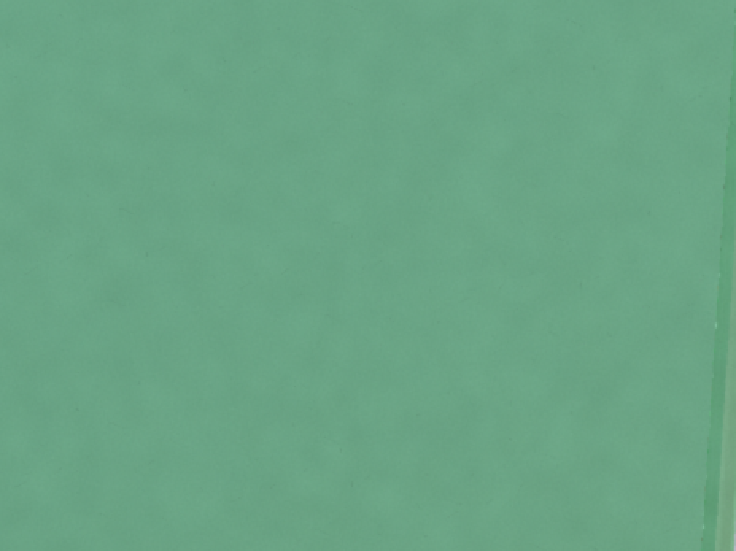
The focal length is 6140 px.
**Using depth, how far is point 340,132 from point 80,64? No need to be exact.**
Around 0.1 metres.

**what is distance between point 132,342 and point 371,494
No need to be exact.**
Just about 0.1 metres.

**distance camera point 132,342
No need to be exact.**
Approximately 2.4 metres.

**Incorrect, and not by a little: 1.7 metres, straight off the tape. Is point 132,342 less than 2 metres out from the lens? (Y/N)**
Y

